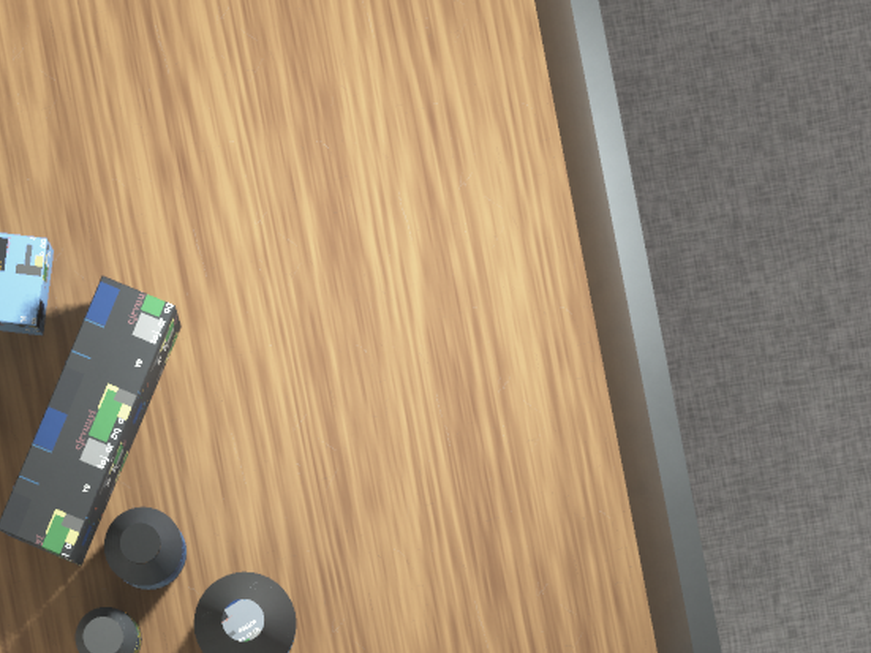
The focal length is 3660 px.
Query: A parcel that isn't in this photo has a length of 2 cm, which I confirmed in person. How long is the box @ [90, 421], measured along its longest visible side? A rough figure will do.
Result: Roughly 21 cm at its longest.
